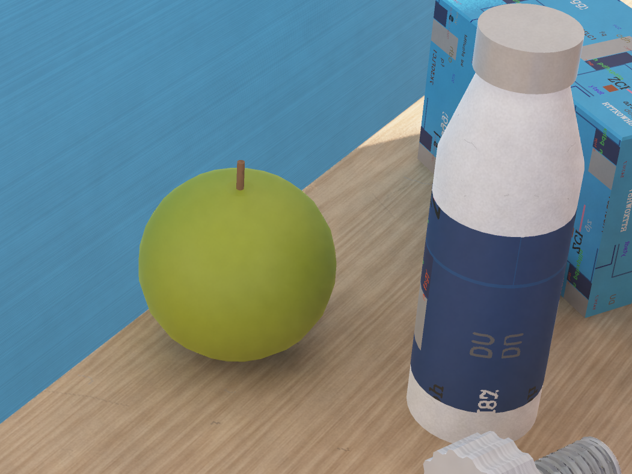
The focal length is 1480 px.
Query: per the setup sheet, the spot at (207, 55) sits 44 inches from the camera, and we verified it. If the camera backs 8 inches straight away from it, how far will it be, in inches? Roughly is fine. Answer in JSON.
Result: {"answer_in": 52}
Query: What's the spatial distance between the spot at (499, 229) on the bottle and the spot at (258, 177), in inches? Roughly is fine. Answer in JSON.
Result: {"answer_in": 4}
